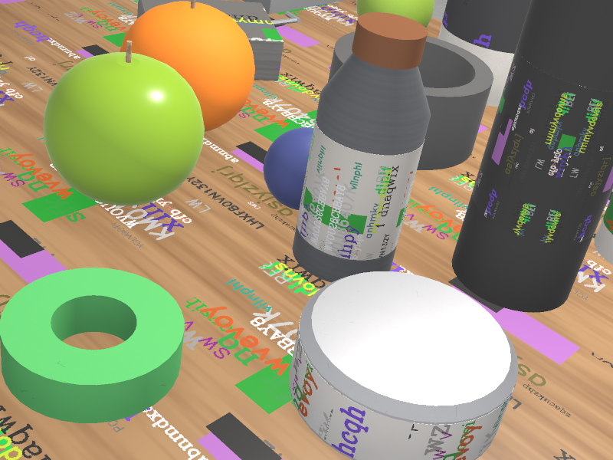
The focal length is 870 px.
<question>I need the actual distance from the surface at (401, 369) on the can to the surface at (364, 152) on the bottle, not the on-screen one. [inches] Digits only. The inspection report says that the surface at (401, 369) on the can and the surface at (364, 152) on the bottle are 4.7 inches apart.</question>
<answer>4.7</answer>
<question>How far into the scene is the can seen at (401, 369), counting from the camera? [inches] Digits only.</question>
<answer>14.5</answer>
